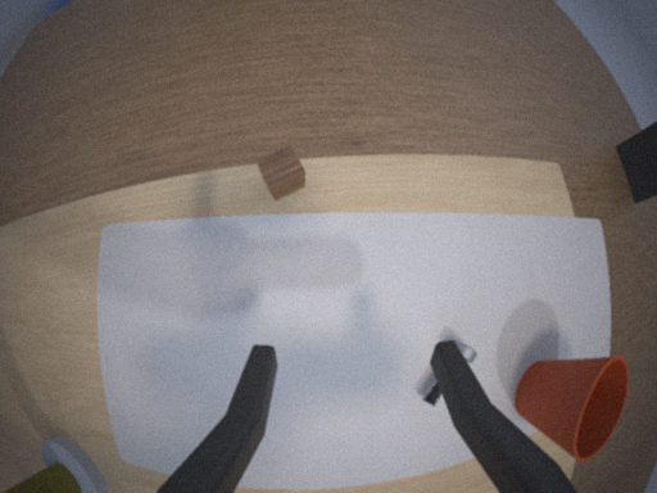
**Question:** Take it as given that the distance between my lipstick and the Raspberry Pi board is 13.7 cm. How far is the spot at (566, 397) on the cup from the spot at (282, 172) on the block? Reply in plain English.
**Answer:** I get 24.9 cm.

